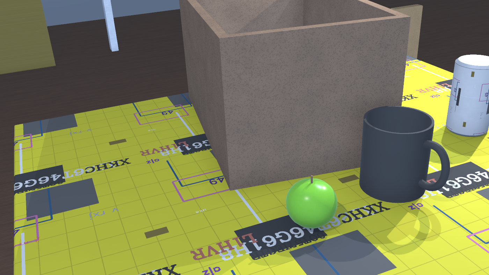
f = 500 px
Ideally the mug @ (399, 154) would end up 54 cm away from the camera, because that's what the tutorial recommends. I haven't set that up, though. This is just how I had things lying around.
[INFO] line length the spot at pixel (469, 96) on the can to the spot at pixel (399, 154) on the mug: 24.2 cm
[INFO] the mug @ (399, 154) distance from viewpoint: 62.5 cm
